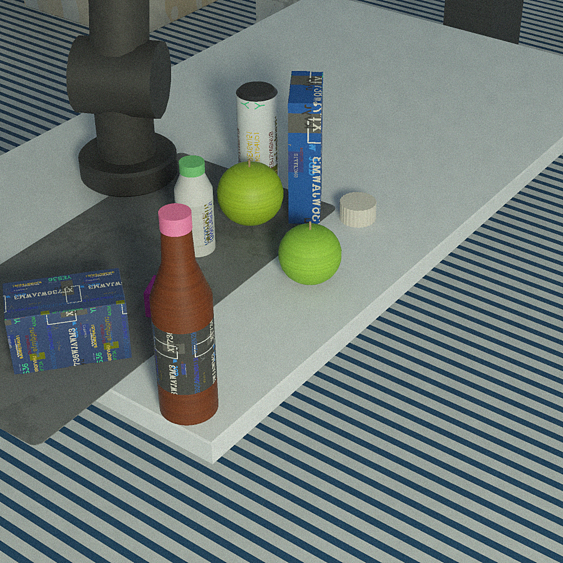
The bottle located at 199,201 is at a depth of 1.342 m.
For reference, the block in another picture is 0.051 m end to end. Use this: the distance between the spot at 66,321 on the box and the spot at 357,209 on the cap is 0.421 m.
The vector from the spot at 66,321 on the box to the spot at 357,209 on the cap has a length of 0.421 m.
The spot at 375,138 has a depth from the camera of 1.634 m.
